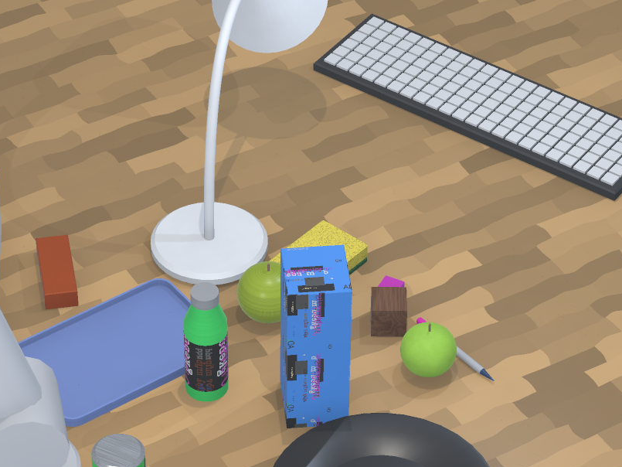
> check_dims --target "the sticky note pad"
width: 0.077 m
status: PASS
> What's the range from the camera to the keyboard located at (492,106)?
3.1 m
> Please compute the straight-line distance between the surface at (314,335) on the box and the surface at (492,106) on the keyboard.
0.6 m
